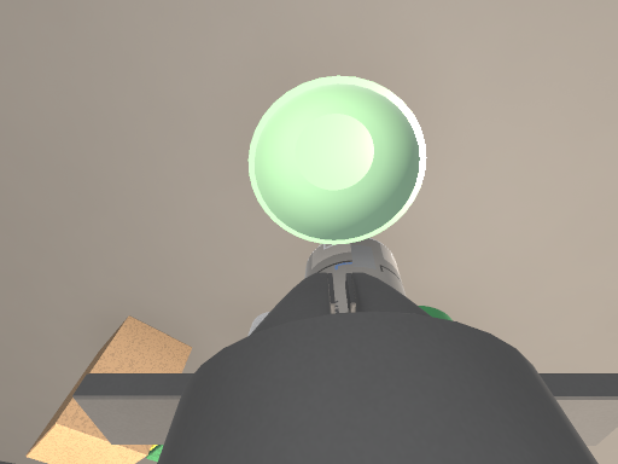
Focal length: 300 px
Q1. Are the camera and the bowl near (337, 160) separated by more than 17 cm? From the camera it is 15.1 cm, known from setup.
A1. no

